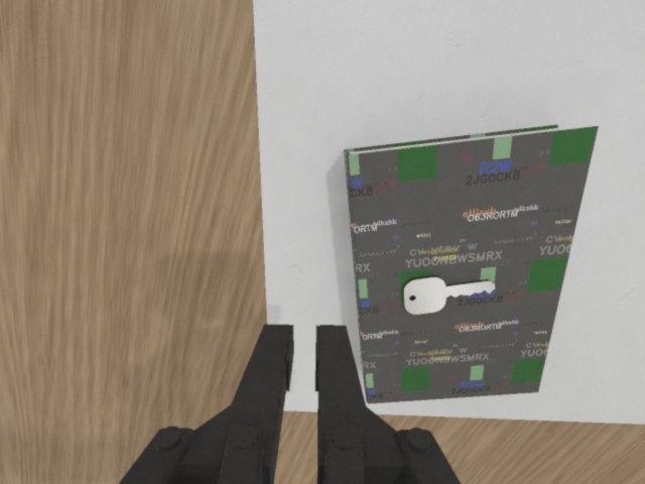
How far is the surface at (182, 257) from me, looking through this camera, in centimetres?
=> 19.9 cm.
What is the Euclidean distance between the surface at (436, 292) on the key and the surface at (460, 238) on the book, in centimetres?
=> 3.4 cm.
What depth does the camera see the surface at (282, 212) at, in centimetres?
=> 18.5 cm.
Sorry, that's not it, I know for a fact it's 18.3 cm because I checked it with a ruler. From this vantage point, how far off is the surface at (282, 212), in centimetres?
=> 18.3 cm.
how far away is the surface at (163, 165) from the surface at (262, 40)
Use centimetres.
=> 8.7 cm.
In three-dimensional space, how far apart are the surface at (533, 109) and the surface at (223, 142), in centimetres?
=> 16.9 cm.
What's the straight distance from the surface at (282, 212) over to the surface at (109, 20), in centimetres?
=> 12.6 cm.
